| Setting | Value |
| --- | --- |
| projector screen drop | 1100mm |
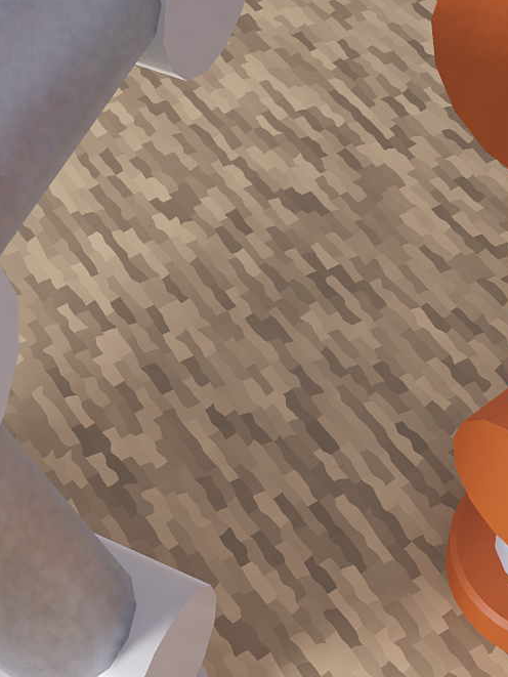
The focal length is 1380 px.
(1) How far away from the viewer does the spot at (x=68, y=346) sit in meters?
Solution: 1.072
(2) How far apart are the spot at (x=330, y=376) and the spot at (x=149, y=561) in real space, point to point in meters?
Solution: 0.32
